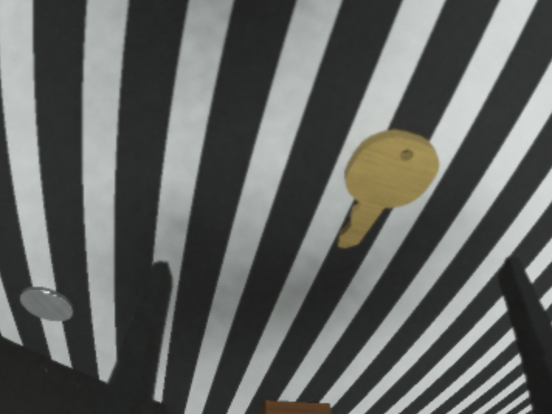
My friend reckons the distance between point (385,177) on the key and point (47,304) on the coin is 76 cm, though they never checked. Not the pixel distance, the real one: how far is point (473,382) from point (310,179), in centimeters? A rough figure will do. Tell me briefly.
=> Straight line: 19 cm.
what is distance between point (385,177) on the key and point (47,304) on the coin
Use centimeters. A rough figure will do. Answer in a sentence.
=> I get 14 cm.
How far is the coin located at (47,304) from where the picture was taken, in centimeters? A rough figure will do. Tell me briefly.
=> Approximately 19 cm.
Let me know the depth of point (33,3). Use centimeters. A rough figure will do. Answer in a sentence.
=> I'd estimate 10 cm.
